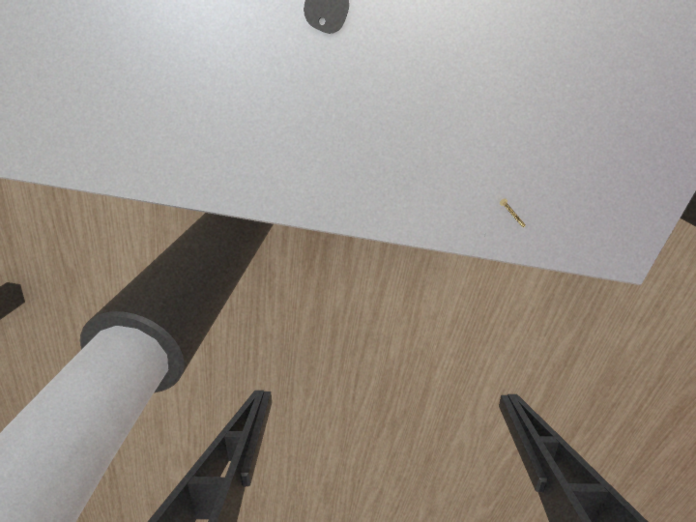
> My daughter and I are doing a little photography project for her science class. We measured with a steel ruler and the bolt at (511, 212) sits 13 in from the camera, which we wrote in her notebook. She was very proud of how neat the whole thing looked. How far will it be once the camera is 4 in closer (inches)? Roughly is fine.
9 in
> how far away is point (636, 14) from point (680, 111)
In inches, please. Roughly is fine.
3 in
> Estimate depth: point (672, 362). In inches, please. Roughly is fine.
60 in
